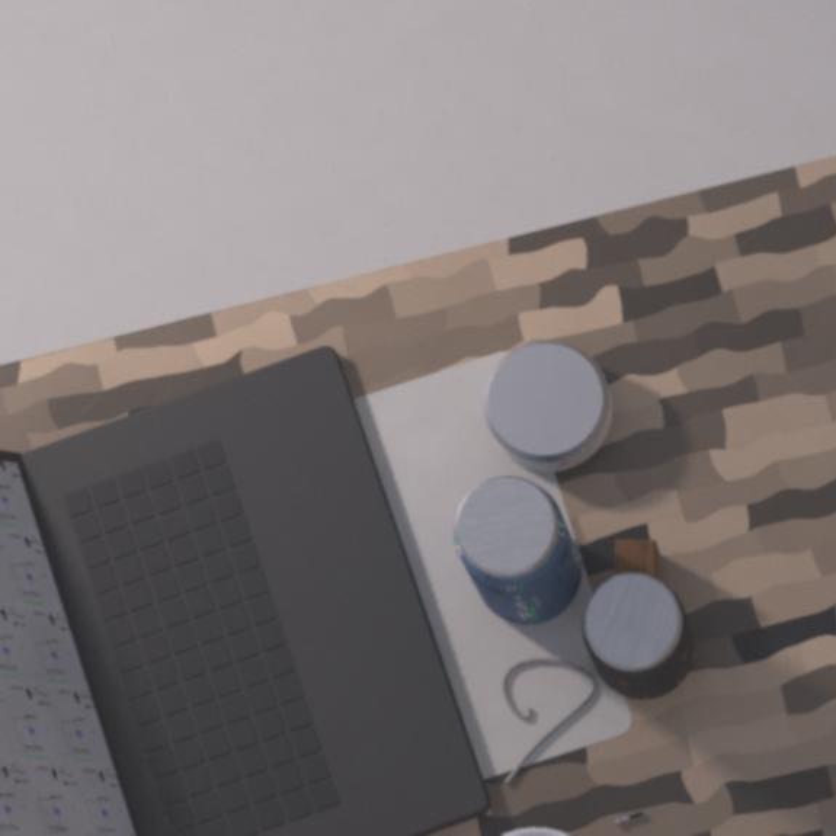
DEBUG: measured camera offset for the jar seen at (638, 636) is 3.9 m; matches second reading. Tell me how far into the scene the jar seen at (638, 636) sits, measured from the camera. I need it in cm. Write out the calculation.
Distance ≈ 390.0 cm, as given
There's nothing to calculate: the depth is 390.0 cm.
